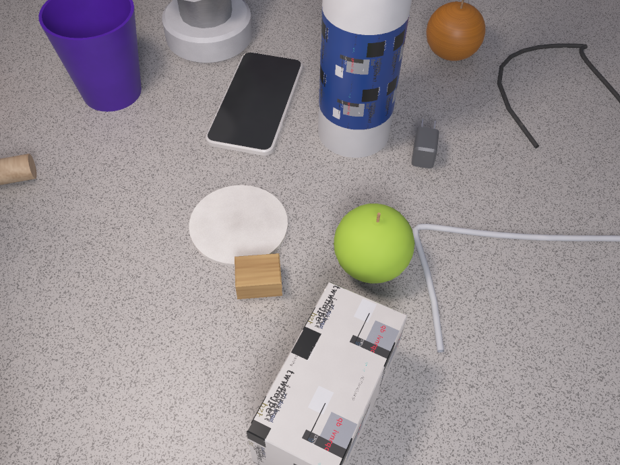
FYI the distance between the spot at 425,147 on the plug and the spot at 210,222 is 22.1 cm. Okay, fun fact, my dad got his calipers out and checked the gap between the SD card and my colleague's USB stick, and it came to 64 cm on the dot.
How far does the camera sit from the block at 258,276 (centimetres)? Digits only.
52.5
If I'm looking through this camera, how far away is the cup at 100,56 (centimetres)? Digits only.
60.1
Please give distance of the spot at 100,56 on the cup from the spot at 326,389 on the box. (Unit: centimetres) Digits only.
39.4
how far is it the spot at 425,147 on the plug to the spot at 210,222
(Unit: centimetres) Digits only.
22.1
